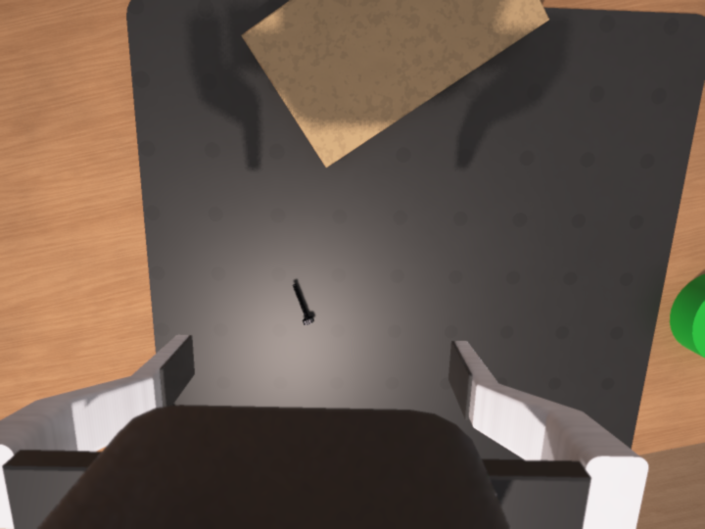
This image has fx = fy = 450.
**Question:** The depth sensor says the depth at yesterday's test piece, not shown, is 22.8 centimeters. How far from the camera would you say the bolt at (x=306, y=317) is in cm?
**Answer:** 27.1 centimeters.

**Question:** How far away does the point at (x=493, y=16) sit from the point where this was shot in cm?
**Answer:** 21.8 centimeters.

